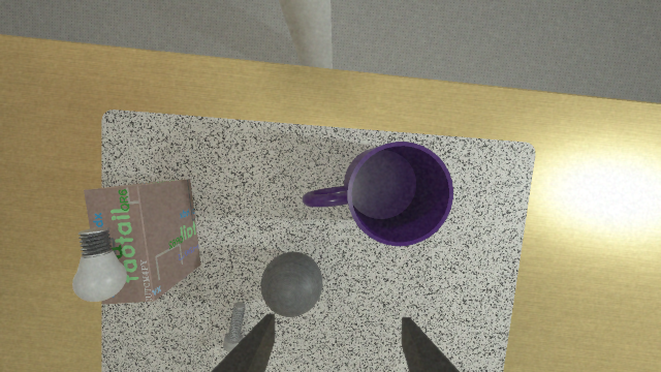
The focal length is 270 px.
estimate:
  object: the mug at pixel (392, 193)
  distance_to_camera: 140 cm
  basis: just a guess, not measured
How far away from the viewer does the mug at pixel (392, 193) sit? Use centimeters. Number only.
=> 26.8
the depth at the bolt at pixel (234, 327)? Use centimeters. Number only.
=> 27.3
